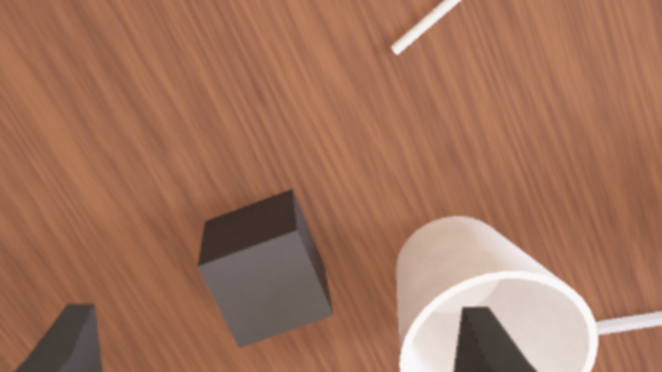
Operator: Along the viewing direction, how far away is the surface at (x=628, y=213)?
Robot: 37.7 centimeters
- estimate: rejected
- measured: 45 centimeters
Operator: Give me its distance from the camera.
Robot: 45 centimeters
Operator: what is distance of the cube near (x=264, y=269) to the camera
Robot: 37.4 centimeters
